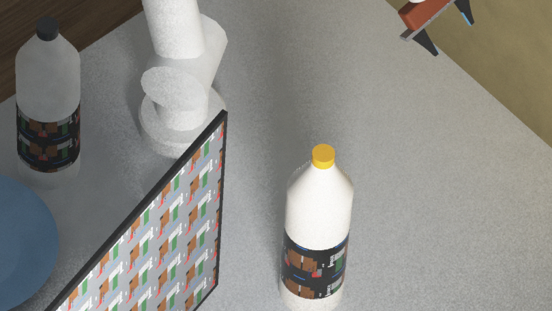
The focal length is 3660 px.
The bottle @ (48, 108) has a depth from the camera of 4.96 m.
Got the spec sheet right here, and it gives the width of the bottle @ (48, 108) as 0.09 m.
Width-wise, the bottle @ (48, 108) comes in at 0.09 m.
